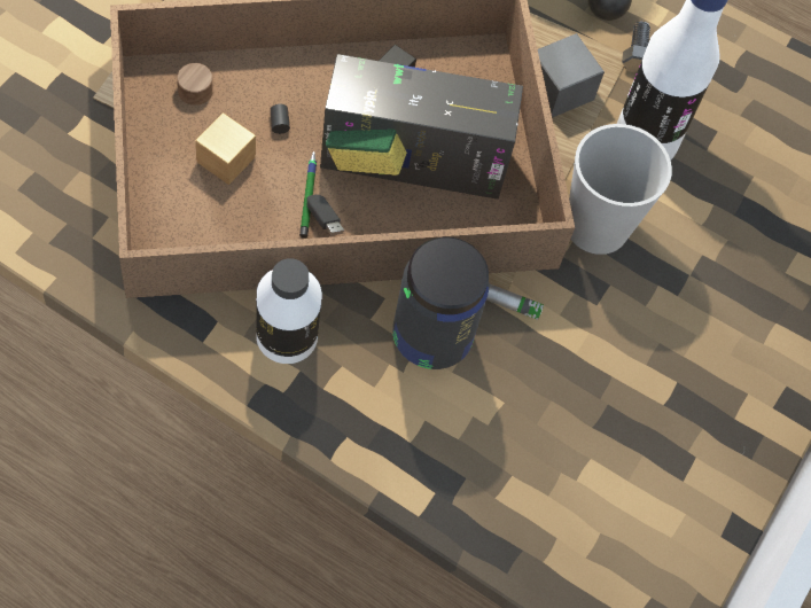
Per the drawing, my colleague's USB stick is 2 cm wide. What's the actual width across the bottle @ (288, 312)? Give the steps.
Distance from the camera ≈ 120.5 cm
Edges: (256, 309), (319, 312)
Span in pixels = √((319 - 256)² + (312 - 309)²) = 63 px
Focal length ≈ 1500 px
Real span = distance from the camera × span in pixels / focal length = 120.5 × 63 / 1500 = 5.1 cm
